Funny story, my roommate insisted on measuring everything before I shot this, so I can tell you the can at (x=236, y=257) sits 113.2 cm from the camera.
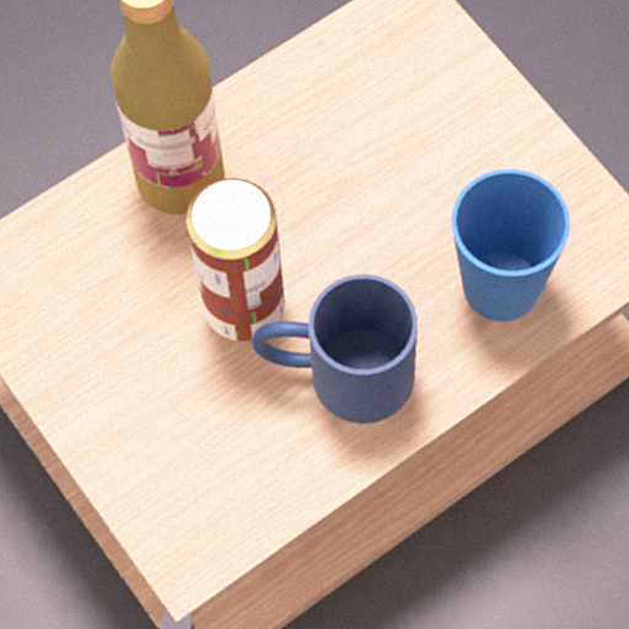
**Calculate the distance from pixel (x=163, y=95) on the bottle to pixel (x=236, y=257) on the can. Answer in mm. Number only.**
109

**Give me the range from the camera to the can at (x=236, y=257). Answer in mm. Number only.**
1132

